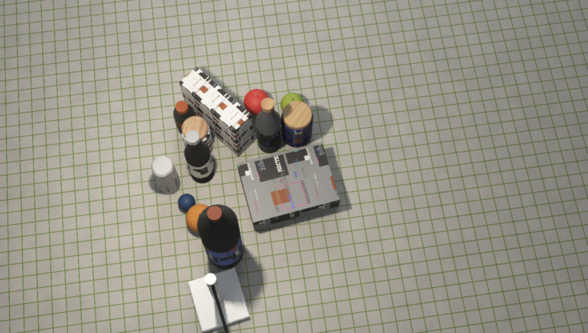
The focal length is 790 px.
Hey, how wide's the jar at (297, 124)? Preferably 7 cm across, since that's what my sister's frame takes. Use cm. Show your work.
Depth: about 190.1 cm
Edges: (281, 124), (312, 124)
Size in the image = 312 - 281 = 31 px
Actual size = depth * size in the image / focal length = 190.1 * 31 / 790 = 7.5 cm
